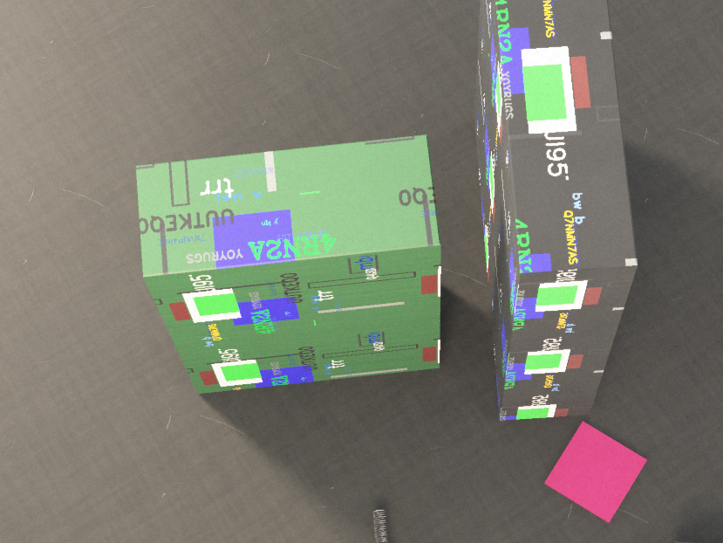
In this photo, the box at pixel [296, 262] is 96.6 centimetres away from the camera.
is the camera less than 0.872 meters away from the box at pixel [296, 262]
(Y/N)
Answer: N
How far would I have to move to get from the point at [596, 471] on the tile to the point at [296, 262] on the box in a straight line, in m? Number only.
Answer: 0.295
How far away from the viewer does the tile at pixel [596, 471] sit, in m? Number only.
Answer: 1.16
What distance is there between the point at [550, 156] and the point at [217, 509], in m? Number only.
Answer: 0.371
